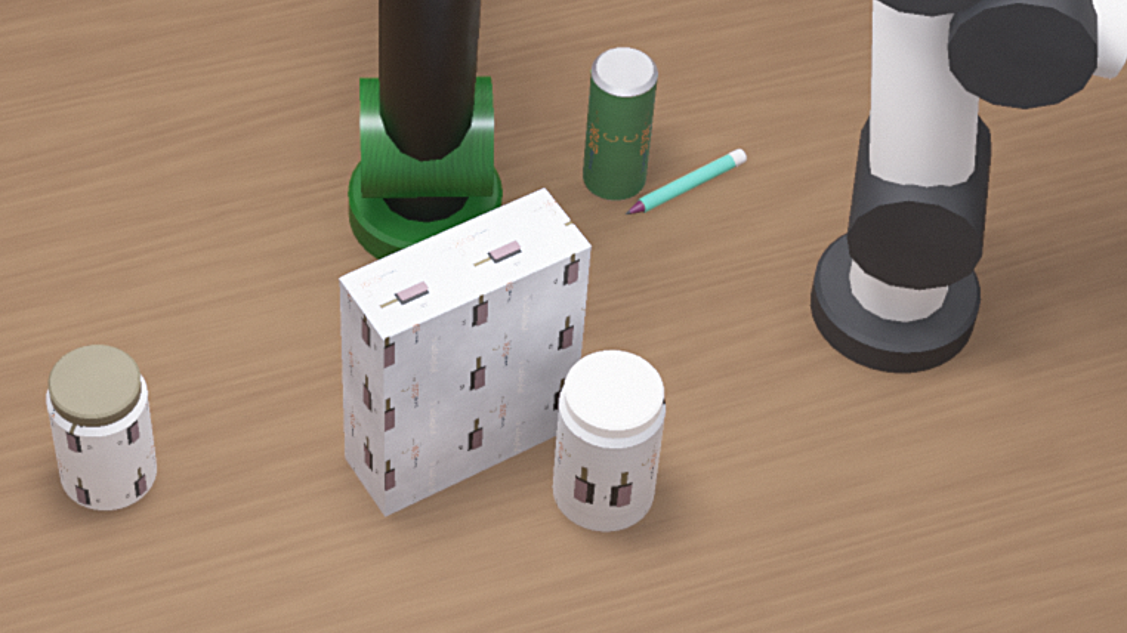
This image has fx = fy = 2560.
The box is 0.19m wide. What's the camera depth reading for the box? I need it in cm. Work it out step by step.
Actual size ≈ 19.0 cm (from the question)
Edge pixels: (343, 405), (584, 300)
Apparent size = √((584 − 343)² + (405 − 300)²) = 263 px
Depth = focal length × actual size ÷ apparent size = 2560 × 19.0 ÷ 263 = 184.9 cm
